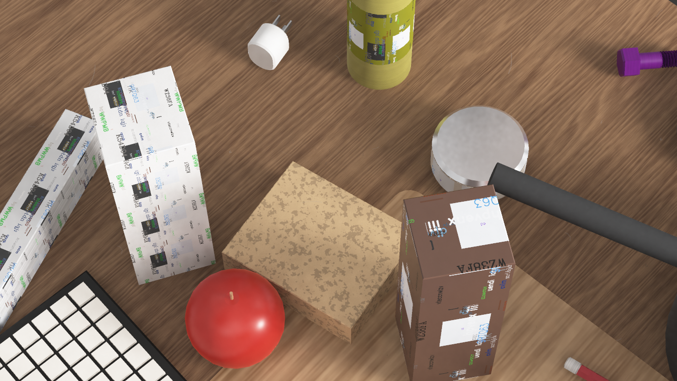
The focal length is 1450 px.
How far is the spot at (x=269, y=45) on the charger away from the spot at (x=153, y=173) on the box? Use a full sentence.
The 3D distance between the spot at (x=269, y=45) on the charger and the spot at (x=153, y=173) on the box comes to 0.266 m.
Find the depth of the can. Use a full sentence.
The range from the camera to the can is 1.265 m.
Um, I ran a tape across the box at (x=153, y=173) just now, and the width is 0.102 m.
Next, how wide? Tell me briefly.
Measured across, the box at (x=153, y=173) comes to 0.102 m.
